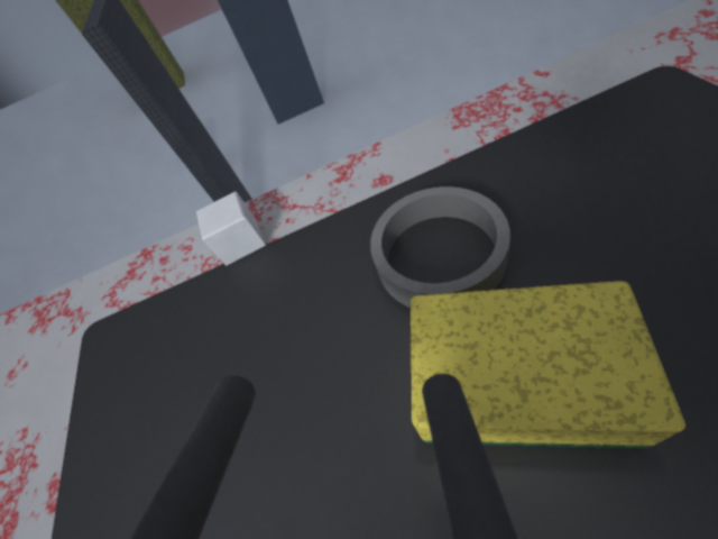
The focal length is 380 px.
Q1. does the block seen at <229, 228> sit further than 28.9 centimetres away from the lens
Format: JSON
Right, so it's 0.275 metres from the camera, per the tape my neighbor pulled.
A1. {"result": false}

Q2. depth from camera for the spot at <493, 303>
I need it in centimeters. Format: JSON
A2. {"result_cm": 18.4}

